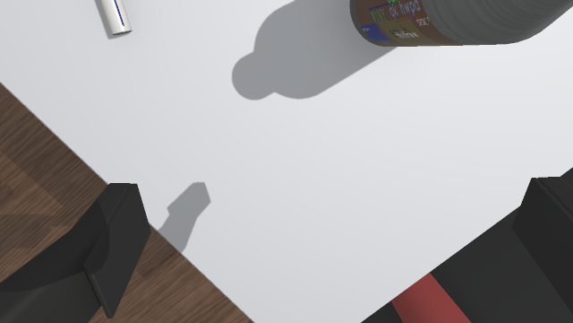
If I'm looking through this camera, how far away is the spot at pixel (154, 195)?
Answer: Around 31.4 cm.
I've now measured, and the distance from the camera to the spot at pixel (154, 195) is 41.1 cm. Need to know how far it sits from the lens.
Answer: 41.1 cm.
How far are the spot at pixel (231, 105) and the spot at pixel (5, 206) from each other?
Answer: Around 141.1 cm.
